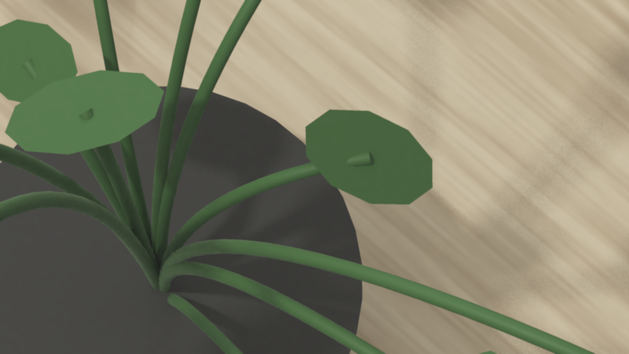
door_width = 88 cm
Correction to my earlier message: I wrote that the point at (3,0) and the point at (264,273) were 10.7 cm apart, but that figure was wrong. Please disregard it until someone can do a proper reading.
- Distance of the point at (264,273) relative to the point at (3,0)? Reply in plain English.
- I'd say 21.6 cm.
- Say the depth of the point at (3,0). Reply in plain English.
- I'd say 88.1 cm.
